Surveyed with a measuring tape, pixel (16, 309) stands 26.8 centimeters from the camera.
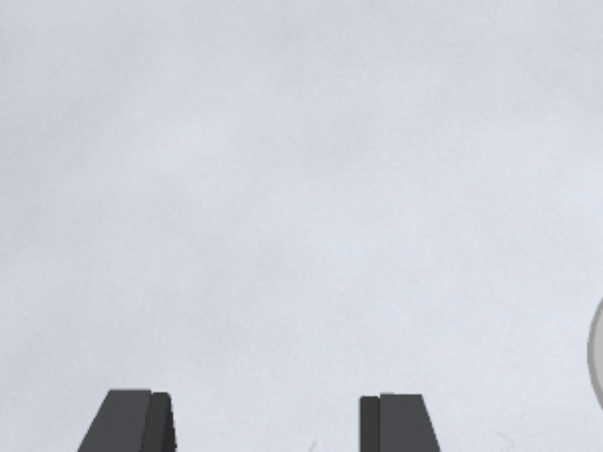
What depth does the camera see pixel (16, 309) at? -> 26.8 centimeters
